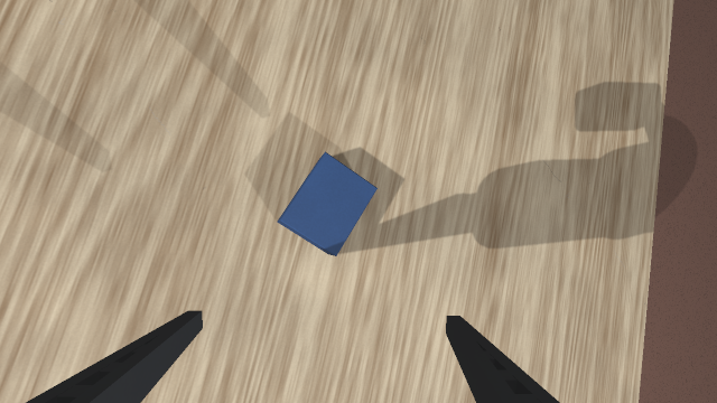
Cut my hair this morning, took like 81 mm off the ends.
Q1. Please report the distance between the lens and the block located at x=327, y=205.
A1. 148 mm

